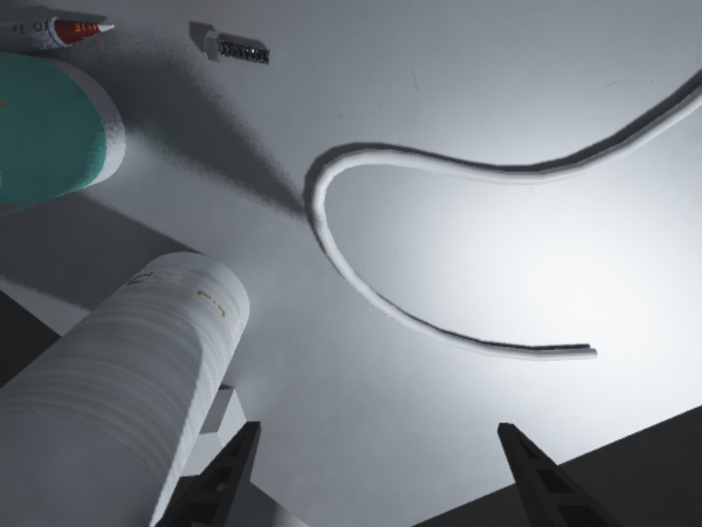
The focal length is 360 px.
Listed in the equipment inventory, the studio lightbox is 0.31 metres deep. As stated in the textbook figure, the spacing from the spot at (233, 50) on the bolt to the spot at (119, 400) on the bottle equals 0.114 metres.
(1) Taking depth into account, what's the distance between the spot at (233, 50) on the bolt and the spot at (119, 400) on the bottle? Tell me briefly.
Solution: It comes to 0.114 metres.
